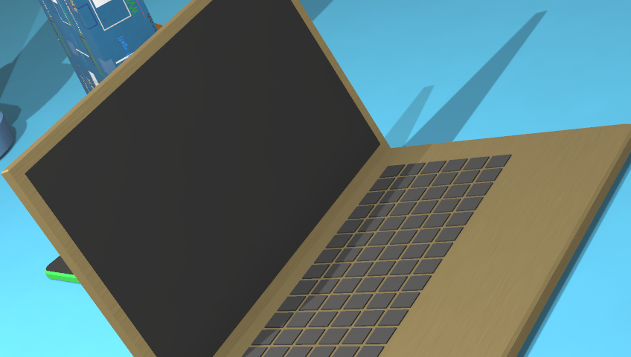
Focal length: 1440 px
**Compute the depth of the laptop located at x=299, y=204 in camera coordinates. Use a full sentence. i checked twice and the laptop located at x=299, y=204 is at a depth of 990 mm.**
The scene depth at the laptop located at x=299, y=204 is 990 mm.

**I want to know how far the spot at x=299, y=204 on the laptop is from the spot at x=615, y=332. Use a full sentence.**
Between the spot at x=299, y=204 on the laptop and the spot at x=615, y=332, the distance is 274 mm.

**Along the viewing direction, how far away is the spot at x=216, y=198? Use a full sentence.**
The spot at x=216, y=198 is at a depth of 932 mm.

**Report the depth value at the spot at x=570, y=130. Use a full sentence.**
The spot at x=570, y=130 is at a depth of 990 mm.

